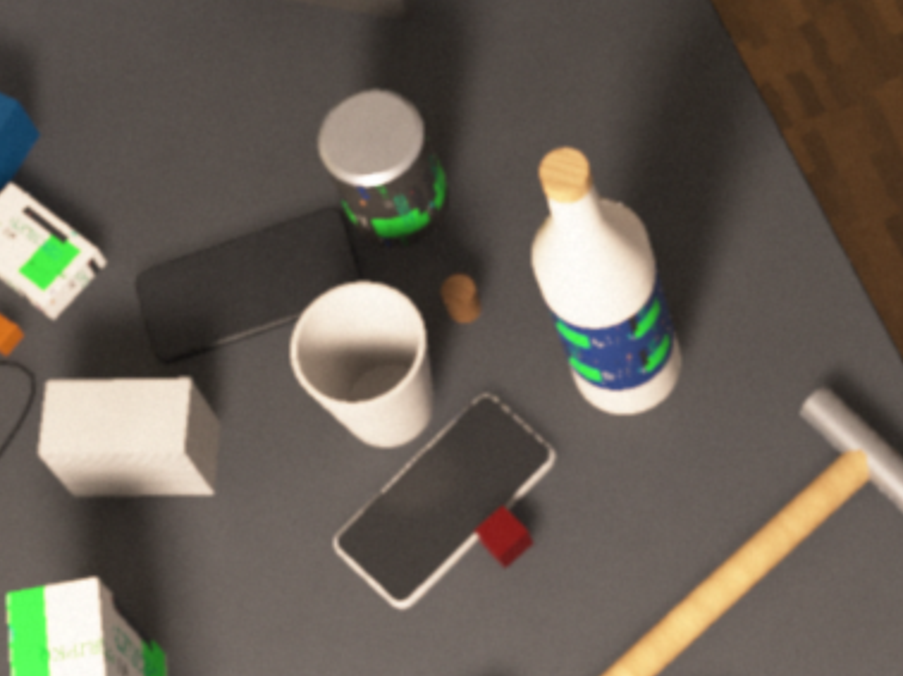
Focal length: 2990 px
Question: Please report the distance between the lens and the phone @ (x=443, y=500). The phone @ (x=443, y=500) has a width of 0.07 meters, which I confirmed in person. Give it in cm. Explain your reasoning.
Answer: True span ≈ 7.0 cm (your figure)
Endpoints: (410, 465), (474, 530)
Span in pixels = √((474 − 410)² + (530 − 465)²) = 91 px
Depth = focal length × true span / span in pixels = 2990 × 7.0 / 91 = 230.0 cm
